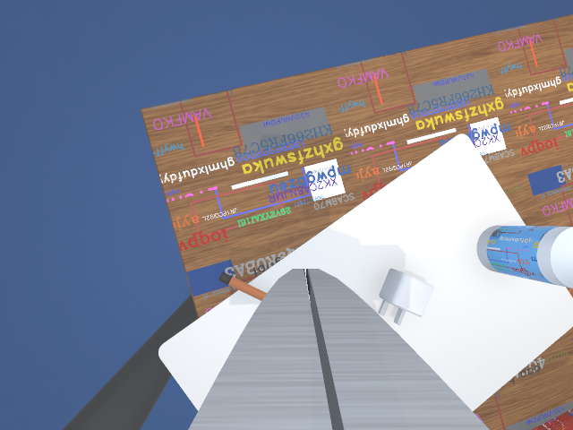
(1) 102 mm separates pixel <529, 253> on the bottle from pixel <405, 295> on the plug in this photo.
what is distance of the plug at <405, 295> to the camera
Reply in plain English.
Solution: 224 mm.
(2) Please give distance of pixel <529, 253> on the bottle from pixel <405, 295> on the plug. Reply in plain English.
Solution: Straight line: 102 mm.
